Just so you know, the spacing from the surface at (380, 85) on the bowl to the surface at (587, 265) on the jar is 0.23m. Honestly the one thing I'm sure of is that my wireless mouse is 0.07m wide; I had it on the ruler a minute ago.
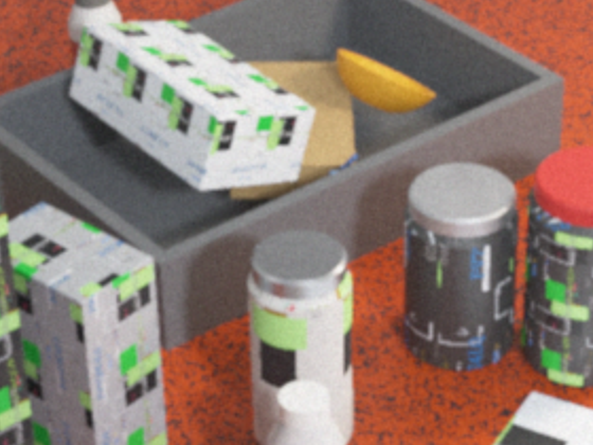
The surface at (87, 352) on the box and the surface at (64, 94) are 0.31m apart.
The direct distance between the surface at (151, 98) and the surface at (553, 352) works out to 0.27m.
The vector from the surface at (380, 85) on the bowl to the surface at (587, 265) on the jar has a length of 0.23m.
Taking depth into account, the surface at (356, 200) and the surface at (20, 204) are 0.19m apart.
